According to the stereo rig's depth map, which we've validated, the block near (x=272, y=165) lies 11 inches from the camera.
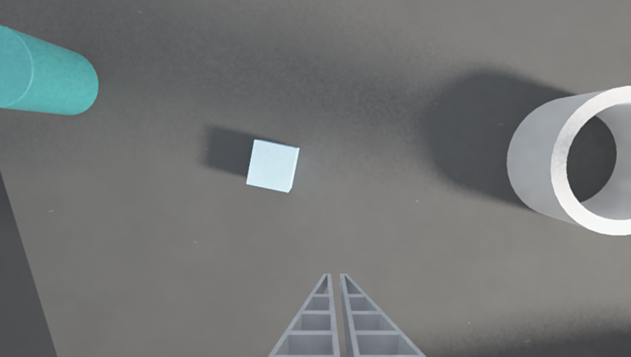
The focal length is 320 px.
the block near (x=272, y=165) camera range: 11 inches
